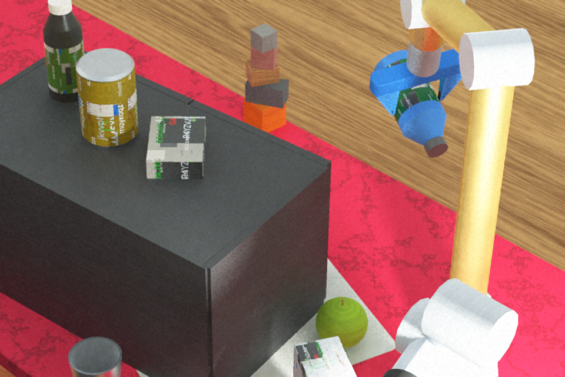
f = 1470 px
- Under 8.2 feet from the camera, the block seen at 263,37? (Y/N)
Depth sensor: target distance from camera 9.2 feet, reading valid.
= N.
